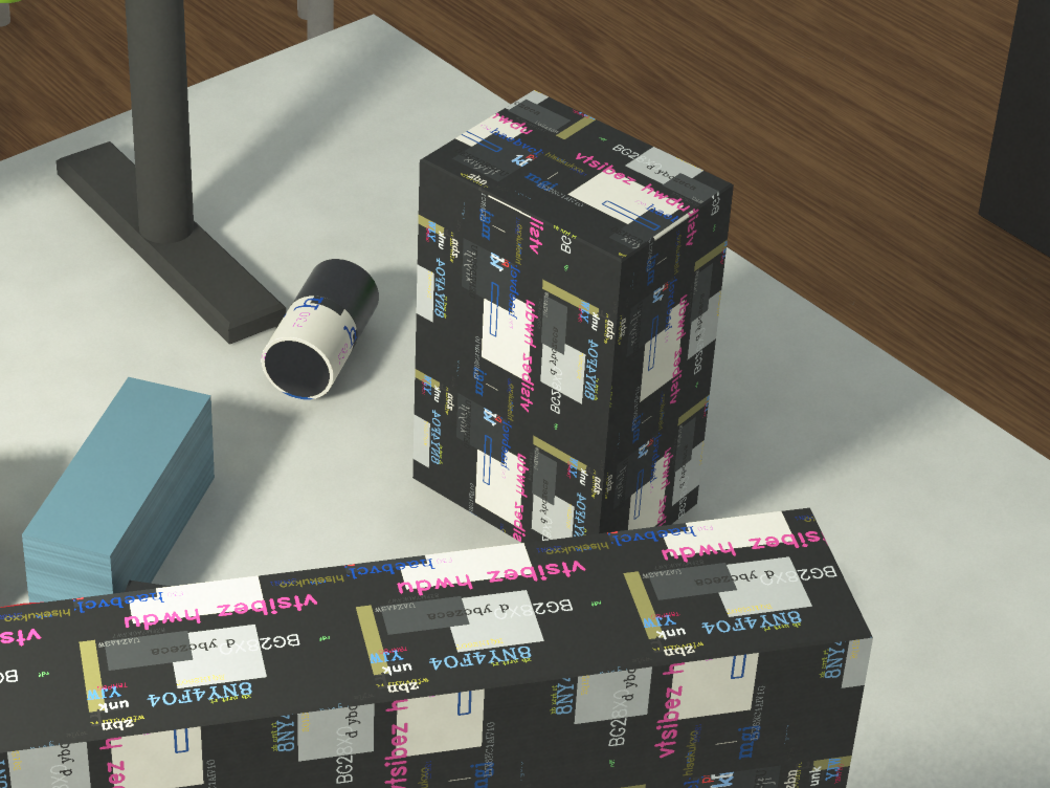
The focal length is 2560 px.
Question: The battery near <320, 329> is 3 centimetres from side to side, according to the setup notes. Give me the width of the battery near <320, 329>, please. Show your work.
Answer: True span ≈ 3.0 cm (your figure)
Answer: 3.0 cm
